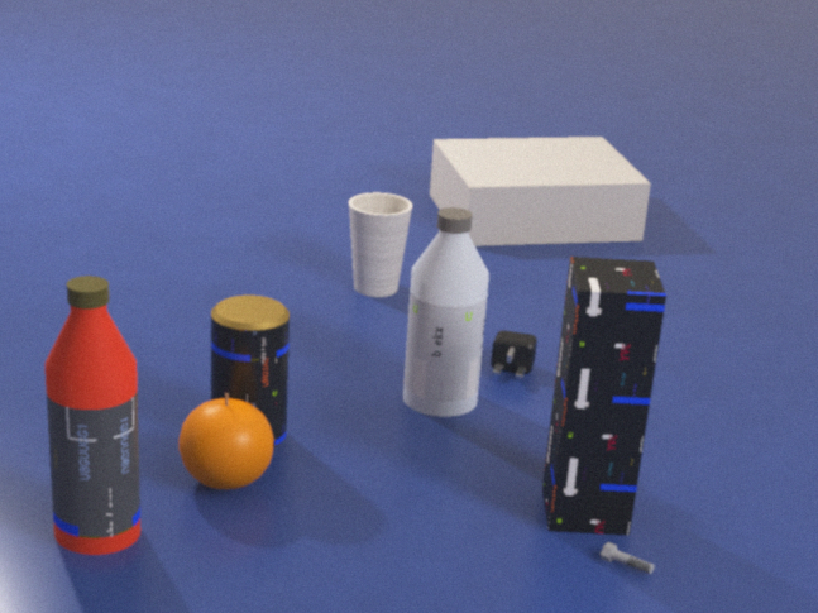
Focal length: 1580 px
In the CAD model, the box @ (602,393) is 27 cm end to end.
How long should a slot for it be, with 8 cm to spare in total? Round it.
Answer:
35 cm
